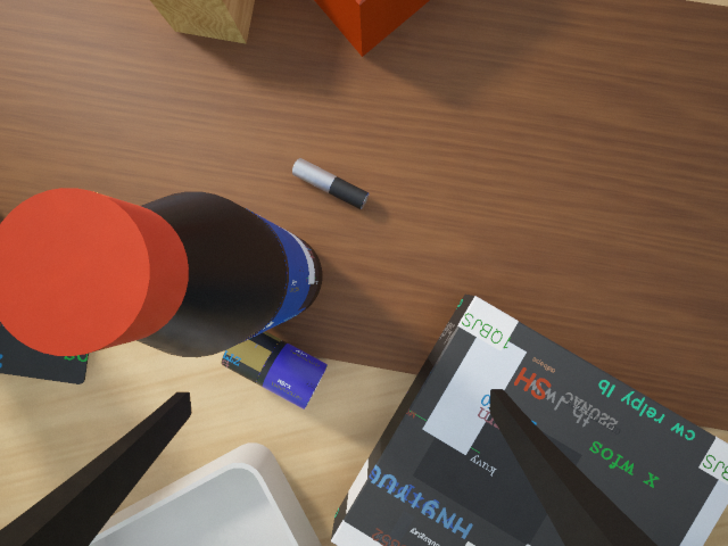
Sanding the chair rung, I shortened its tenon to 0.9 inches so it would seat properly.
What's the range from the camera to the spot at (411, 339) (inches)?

About 7.9 inches

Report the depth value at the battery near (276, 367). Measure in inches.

About 7 inches

